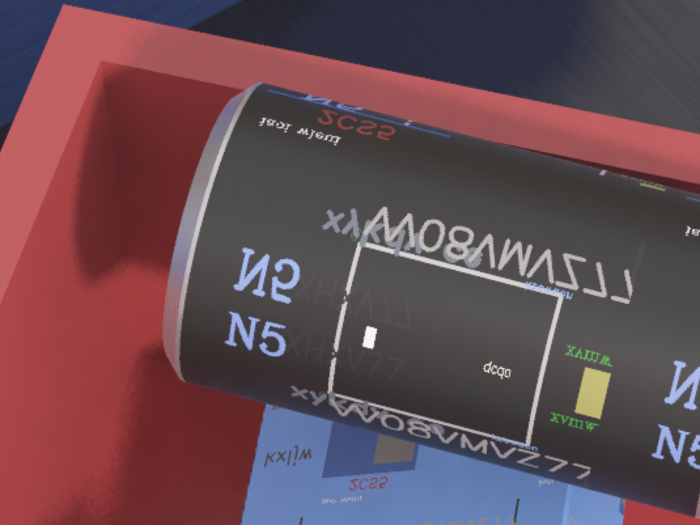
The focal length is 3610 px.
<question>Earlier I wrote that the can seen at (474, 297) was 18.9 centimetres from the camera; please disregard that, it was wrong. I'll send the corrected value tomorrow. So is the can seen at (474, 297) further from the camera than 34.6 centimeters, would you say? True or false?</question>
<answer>True.</answer>
